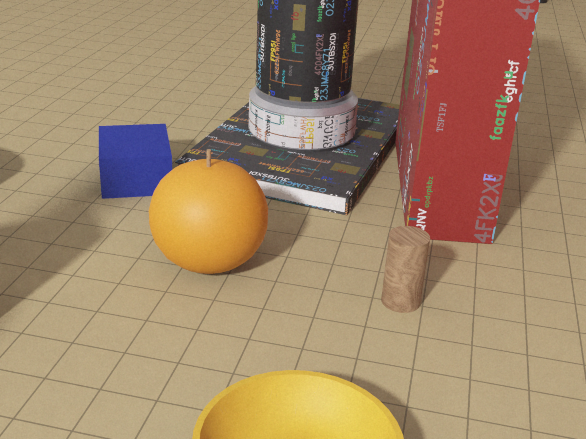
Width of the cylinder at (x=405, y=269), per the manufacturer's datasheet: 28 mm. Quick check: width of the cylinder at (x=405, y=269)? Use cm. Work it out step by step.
Actual size = 2.8 cm (as stated)
So the width is 2.8 cm.
